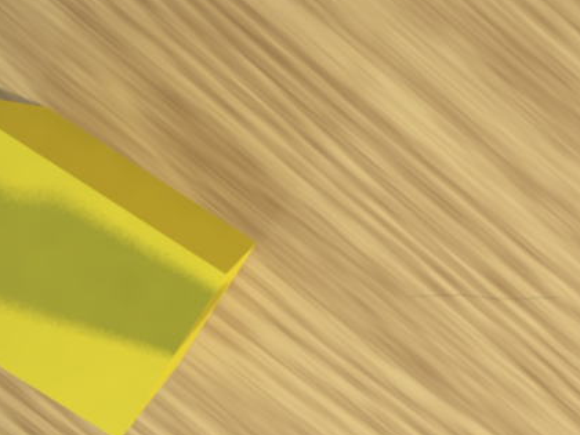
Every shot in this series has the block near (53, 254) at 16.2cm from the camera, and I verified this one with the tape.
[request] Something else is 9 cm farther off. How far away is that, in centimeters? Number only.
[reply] 25.2
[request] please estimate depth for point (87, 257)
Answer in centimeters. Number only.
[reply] 16.2
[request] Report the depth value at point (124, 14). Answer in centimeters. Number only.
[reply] 21.5
